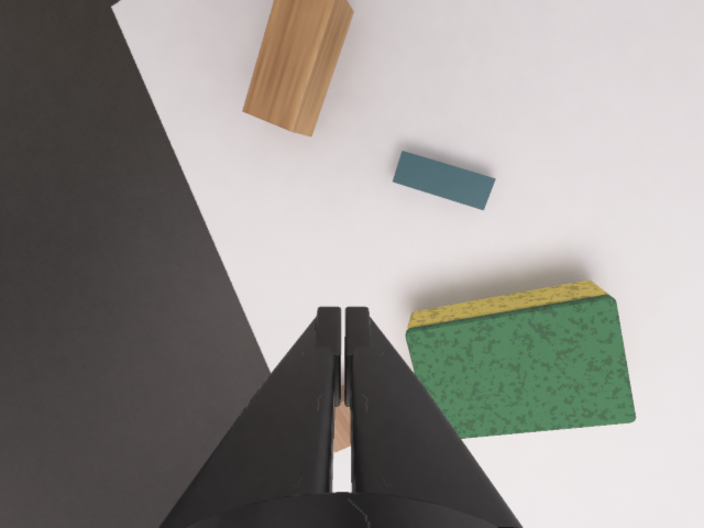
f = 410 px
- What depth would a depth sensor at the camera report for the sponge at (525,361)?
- The camera depth at the sponge at (525,361) is 8.4 inches.
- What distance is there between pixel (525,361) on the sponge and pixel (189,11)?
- Measured in 3D, the distance from pixel (525,361) on the sponge to pixel (189,11) is 11 inches.
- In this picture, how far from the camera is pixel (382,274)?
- Pixel (382,274) is at a depth of 10.1 inches.
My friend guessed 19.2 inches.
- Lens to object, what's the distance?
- Pixel (382,274) is at a depth of 10.1 inches.
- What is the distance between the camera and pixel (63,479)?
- The range from the camera to pixel (63,479) is 51.5 inches.
